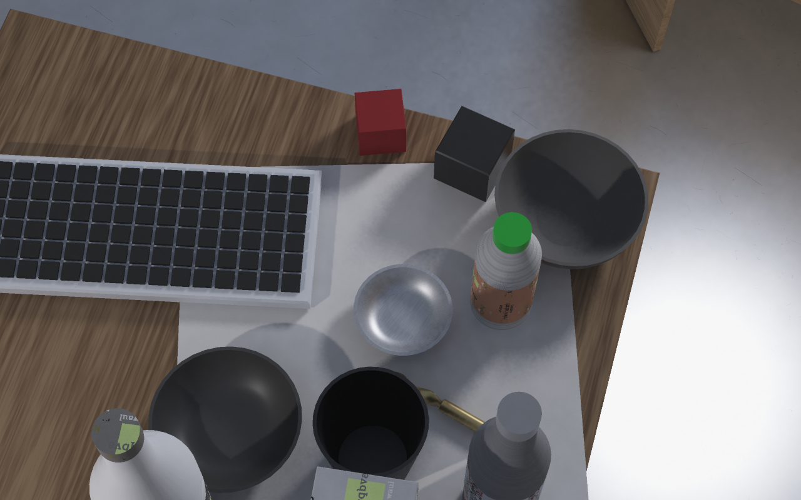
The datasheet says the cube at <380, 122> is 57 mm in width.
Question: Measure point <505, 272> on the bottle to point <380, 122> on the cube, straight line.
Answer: 292 mm

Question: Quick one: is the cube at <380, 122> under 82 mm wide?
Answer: Yes

